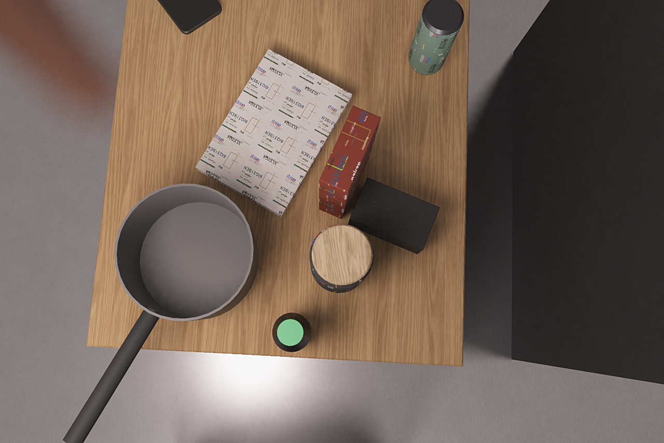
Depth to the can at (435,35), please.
approx. 79 cm
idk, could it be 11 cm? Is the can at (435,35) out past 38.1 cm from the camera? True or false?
true
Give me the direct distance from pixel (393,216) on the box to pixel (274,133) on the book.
approx. 20.5 cm
